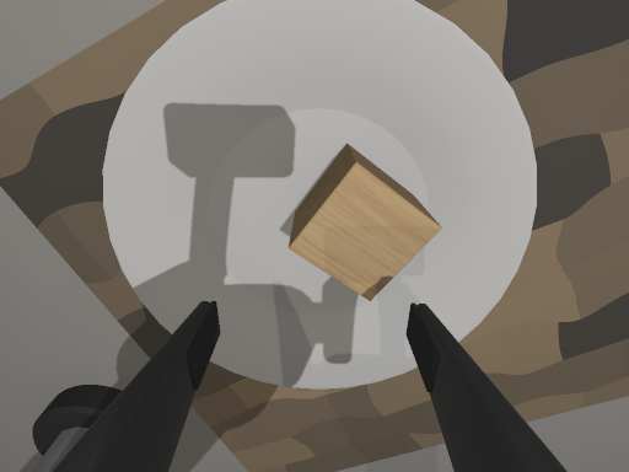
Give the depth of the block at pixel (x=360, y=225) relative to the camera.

14.1 centimetres

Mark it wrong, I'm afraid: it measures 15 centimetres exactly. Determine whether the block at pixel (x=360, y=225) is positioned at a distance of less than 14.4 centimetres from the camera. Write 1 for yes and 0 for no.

0

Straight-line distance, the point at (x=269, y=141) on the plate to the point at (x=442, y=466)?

34.2 centimetres

